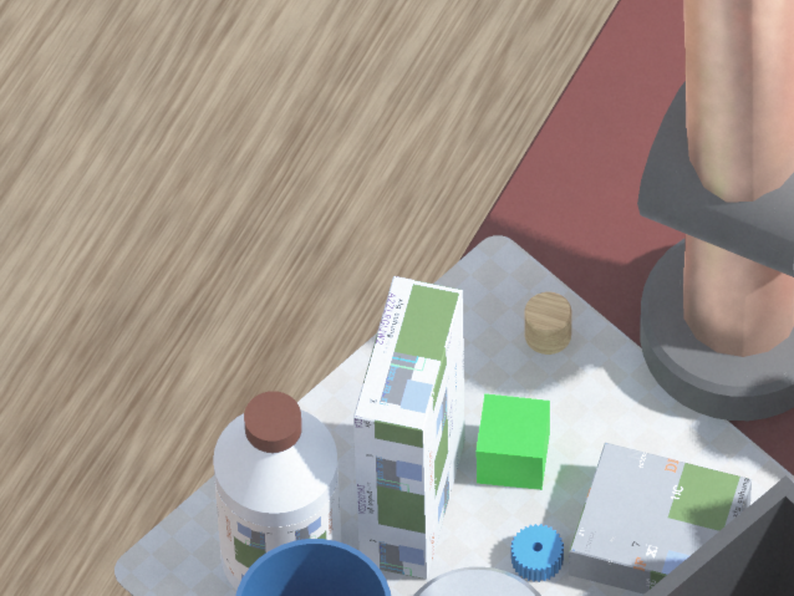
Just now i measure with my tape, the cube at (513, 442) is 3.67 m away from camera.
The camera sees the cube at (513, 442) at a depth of 3.67 m.
